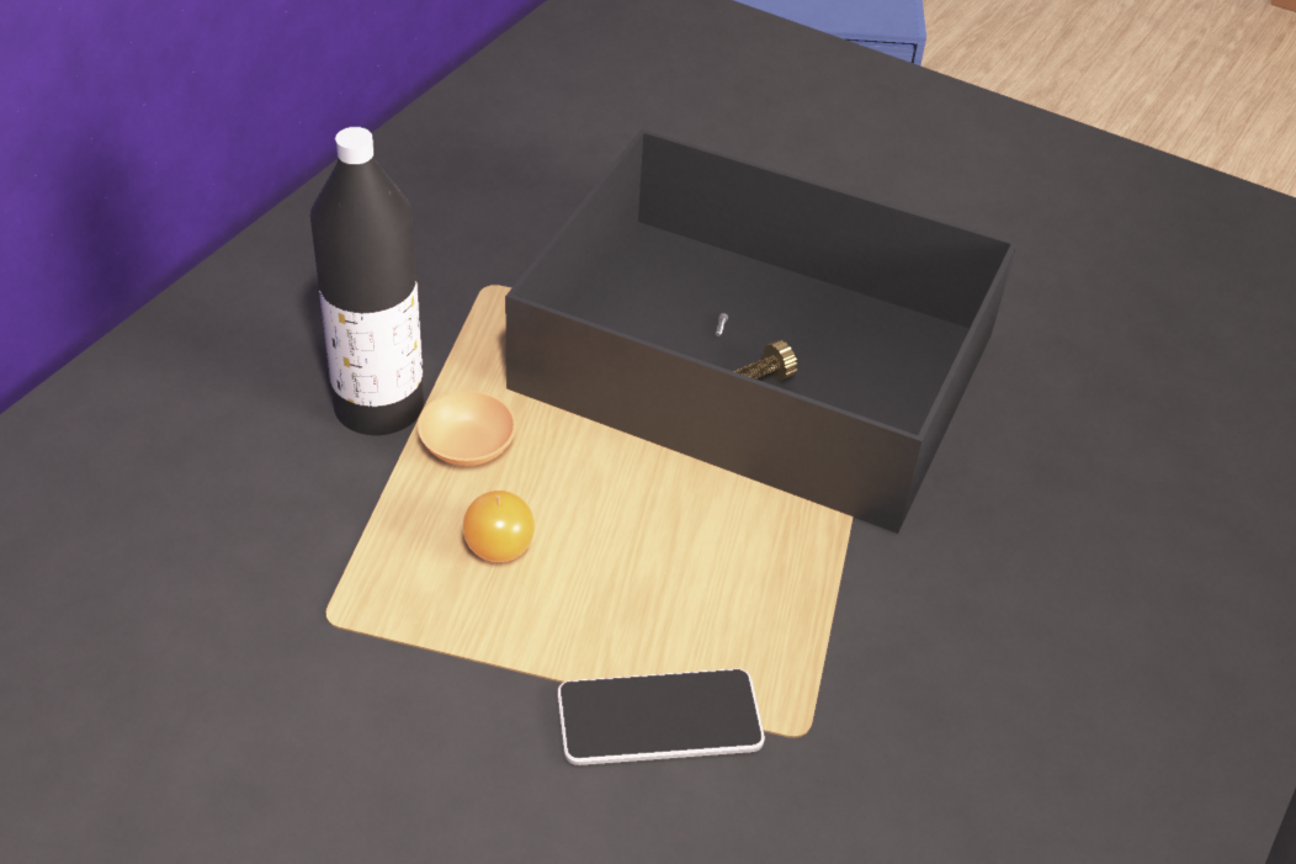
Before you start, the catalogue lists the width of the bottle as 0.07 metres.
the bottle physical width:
0.07 metres
